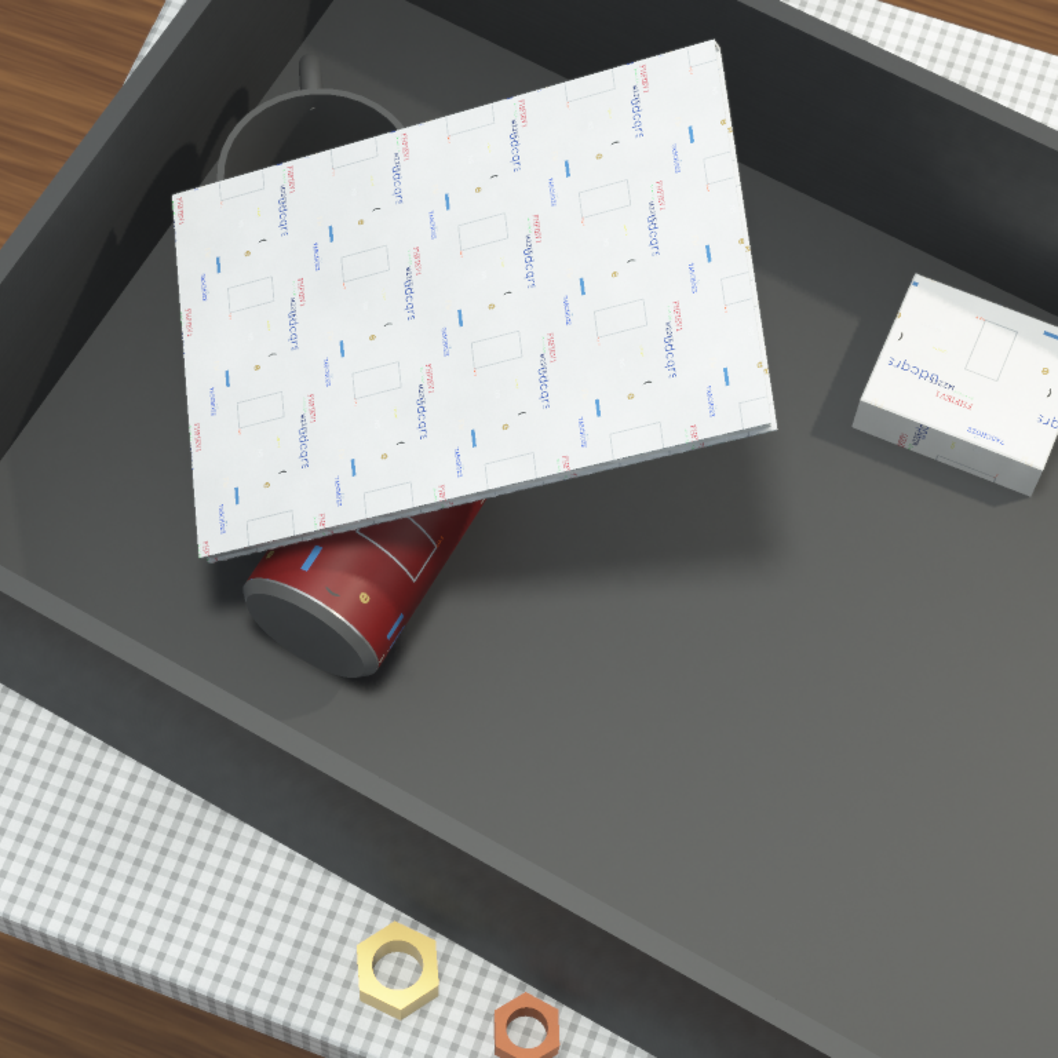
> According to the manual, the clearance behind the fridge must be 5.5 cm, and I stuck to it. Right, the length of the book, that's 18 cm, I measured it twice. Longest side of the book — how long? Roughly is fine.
18 cm
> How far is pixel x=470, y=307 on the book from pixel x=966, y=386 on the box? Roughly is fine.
18 cm
